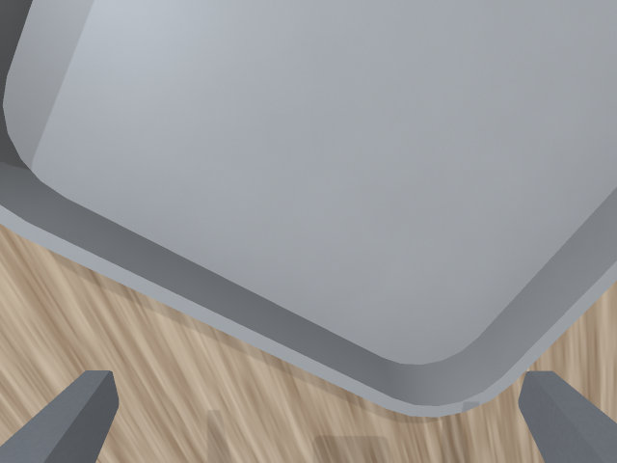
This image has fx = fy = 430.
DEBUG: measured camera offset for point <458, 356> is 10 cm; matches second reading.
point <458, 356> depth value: 10 cm
